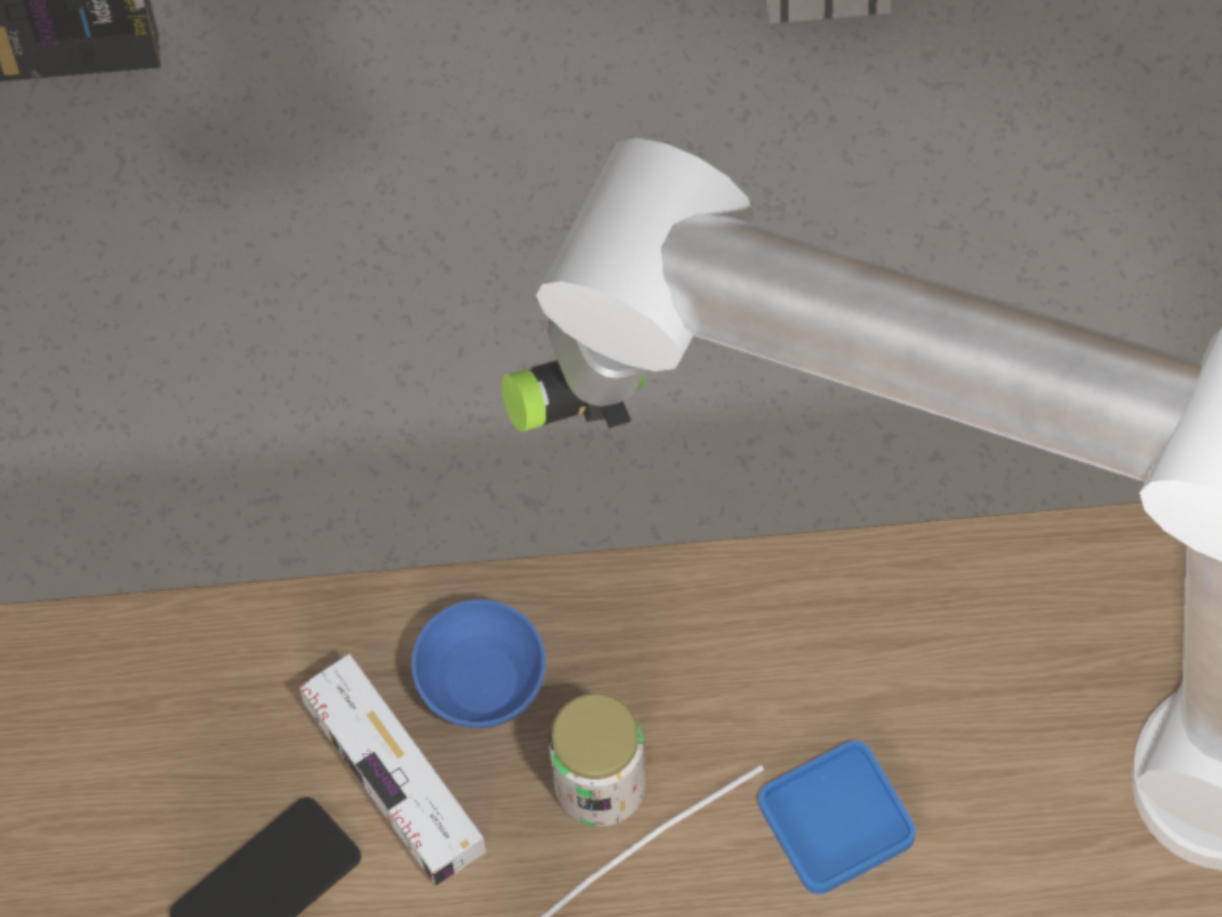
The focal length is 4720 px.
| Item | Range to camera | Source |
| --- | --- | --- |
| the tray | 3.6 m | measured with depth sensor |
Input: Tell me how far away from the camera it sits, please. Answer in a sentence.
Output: The camera sees the tray at a depth of 3.6 m.
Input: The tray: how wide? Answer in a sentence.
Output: The span of the tray from edge to edge is 0.1 m.
